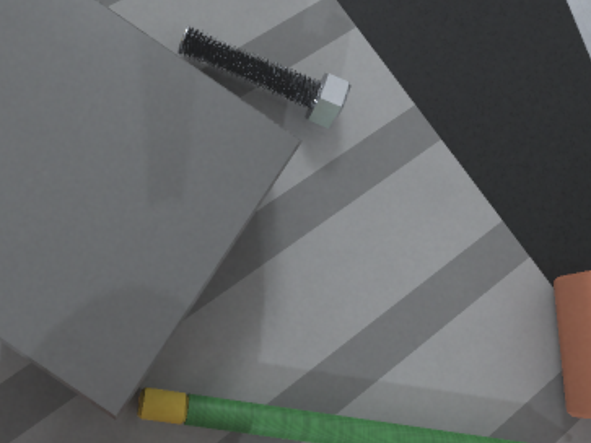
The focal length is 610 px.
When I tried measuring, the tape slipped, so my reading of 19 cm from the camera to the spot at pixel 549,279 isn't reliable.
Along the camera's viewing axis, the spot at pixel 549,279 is 21.9 cm out.
